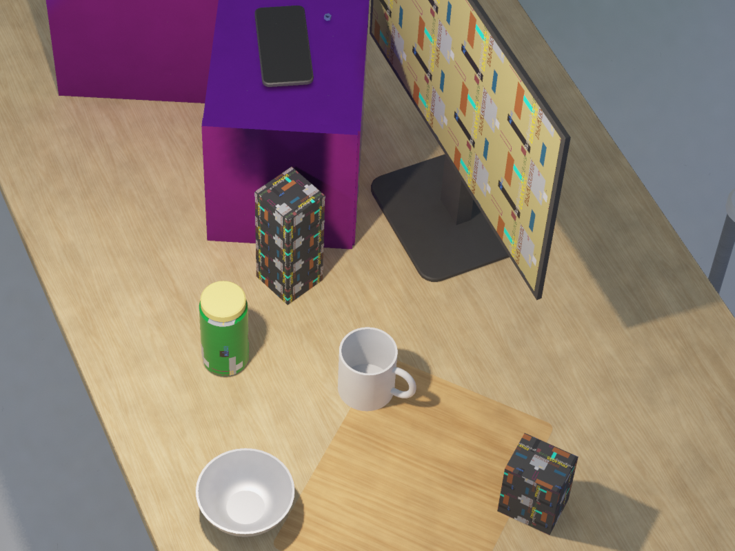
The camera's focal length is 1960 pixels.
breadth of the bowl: 13 centimetres.
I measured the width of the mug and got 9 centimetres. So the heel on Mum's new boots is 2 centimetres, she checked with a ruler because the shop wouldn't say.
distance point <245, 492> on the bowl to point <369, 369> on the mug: 26 centimetres.
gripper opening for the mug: 9 centimetres.
